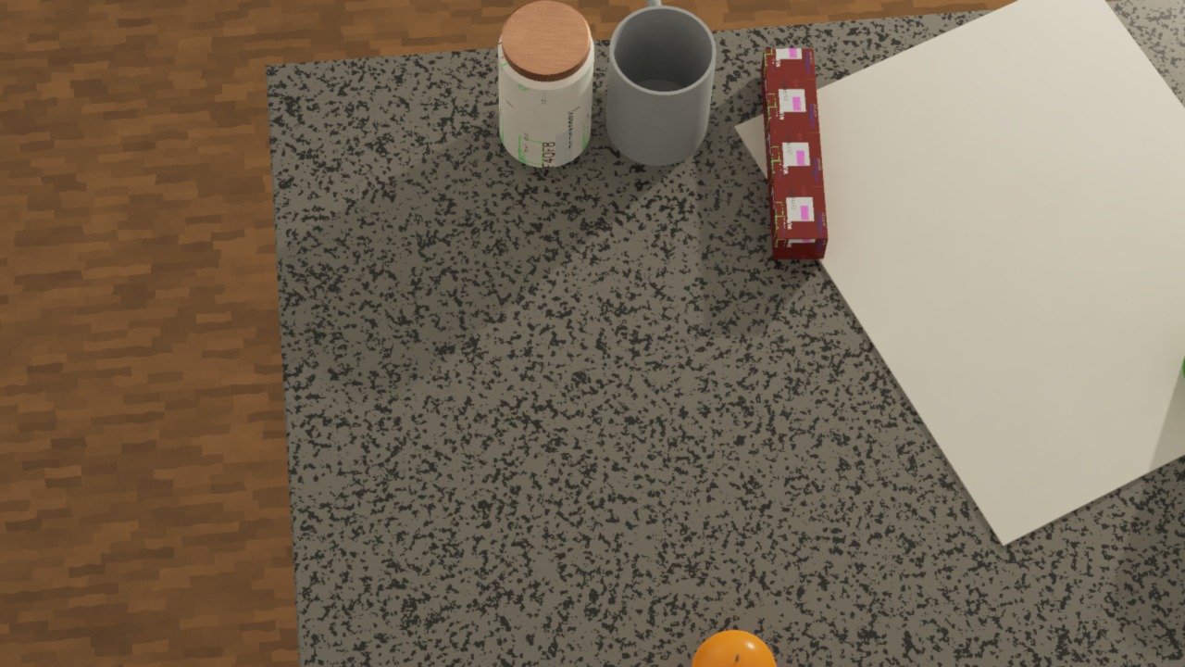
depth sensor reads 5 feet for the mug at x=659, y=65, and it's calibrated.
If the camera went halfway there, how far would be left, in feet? Going by the figure you gave, it's 2.5 feet.
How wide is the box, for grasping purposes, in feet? 0.1 feet
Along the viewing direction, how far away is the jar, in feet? That's 4.7 feet.
